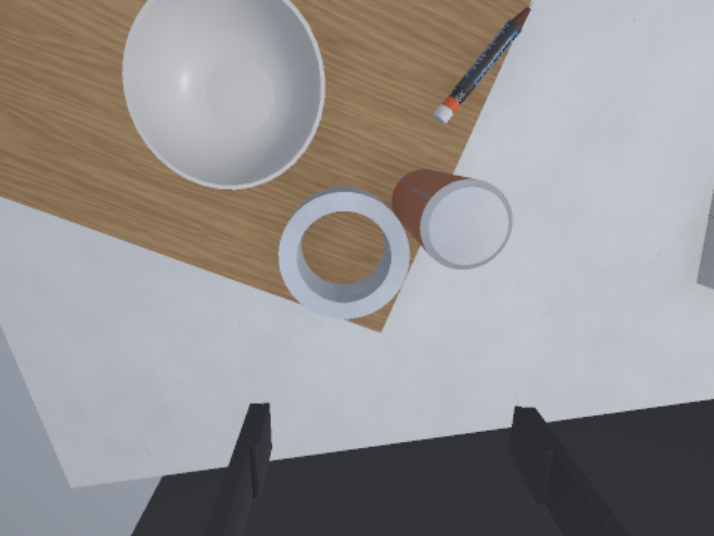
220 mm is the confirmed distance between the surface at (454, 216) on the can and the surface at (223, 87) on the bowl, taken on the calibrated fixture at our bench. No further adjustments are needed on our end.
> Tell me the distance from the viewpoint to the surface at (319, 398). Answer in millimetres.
416 mm
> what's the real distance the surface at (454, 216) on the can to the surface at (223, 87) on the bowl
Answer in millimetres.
220 mm
